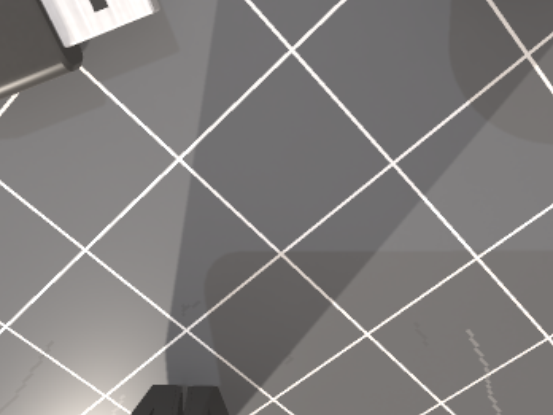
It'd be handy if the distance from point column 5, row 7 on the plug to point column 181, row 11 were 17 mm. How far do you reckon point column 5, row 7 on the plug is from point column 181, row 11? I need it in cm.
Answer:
~2 cm.
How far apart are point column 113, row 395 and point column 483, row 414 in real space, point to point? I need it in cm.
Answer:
~6.9 cm.
